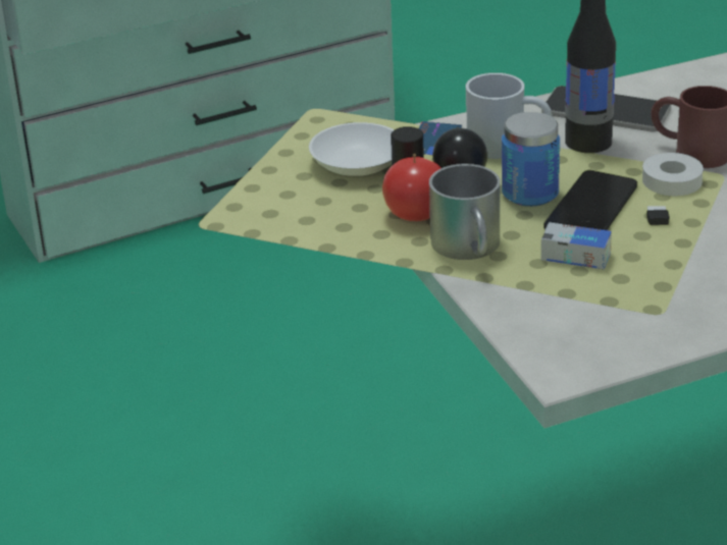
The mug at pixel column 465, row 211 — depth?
1.75 m
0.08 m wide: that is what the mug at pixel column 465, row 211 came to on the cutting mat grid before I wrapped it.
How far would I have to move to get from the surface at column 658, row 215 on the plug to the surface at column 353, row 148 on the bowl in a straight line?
0.42 m
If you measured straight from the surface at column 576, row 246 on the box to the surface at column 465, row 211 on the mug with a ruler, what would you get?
0.13 m
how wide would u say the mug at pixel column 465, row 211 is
0.08 m
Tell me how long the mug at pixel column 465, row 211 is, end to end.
0.12 m
